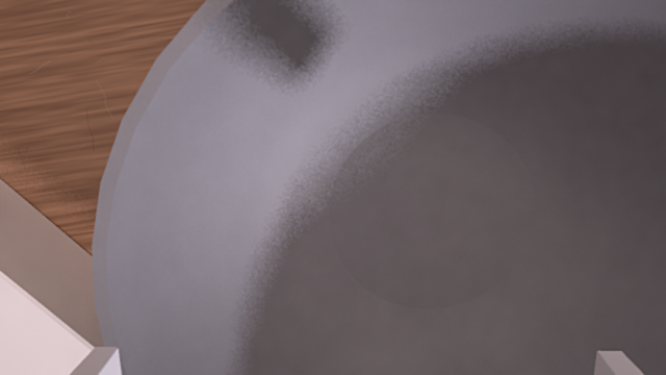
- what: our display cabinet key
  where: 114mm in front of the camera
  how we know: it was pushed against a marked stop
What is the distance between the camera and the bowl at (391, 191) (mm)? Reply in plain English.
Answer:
Depth: 172mm.
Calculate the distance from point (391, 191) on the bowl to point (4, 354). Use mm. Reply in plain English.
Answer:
119mm
